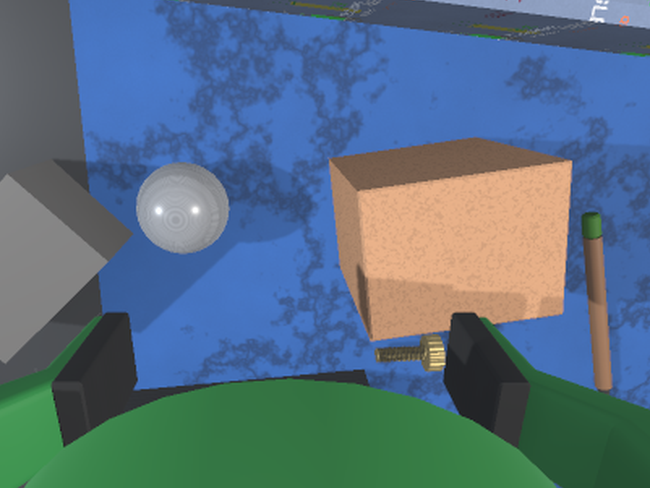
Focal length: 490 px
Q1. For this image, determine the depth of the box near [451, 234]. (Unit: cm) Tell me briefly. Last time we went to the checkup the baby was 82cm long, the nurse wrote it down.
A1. Its depth is about 16.6cm.

